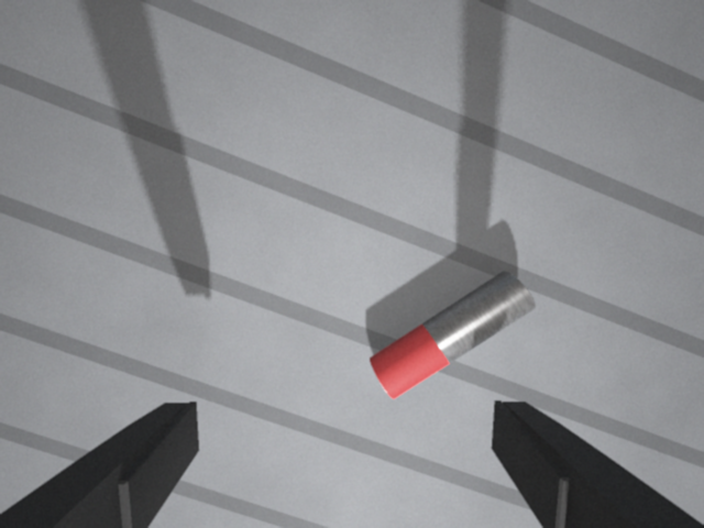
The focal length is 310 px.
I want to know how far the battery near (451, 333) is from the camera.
~11.5 centimetres
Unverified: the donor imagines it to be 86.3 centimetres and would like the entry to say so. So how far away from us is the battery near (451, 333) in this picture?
~11.5 centimetres
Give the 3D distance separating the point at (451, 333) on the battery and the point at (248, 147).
~10.7 centimetres
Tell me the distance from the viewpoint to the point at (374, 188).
~12.5 centimetres
